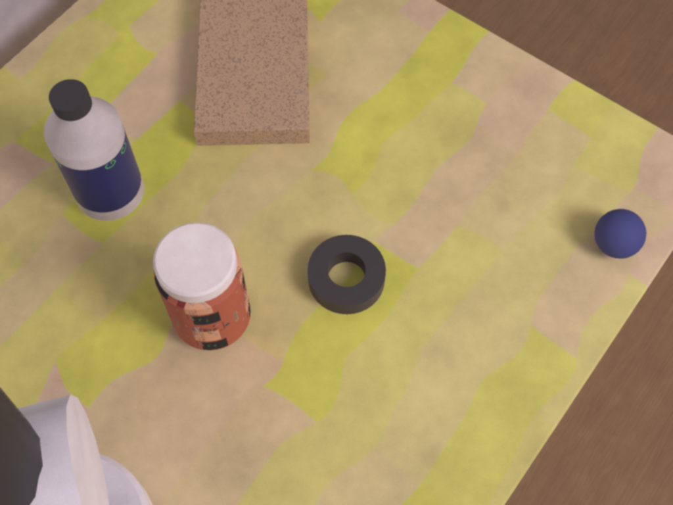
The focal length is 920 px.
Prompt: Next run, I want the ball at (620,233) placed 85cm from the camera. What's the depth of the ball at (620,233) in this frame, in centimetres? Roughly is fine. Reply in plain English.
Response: In camera coordinates, the ball at (620,233) has a depth of 77cm.

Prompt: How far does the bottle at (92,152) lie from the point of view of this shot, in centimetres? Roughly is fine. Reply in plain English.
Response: Measured from the camera, the bottle at (92,152) is 73cm away.

